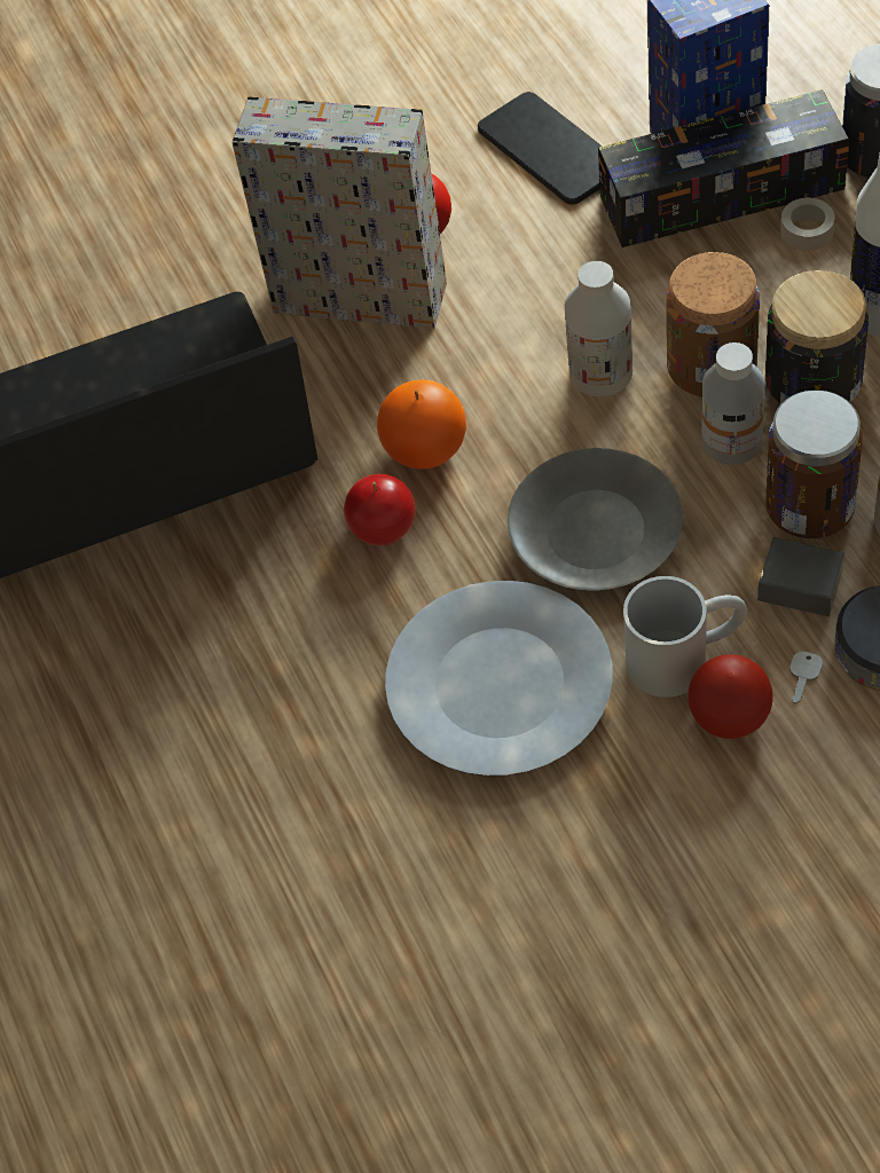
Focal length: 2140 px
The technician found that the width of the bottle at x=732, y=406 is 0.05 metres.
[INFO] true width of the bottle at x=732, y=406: 0.05 metres
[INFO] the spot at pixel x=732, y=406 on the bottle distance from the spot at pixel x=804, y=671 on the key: 0.23 metres
